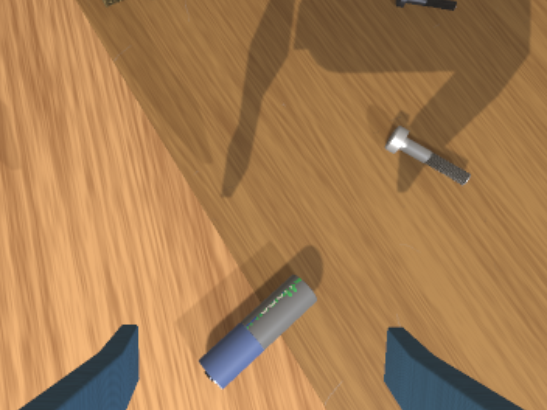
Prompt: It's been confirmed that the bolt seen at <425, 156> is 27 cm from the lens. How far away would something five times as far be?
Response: 135 cm

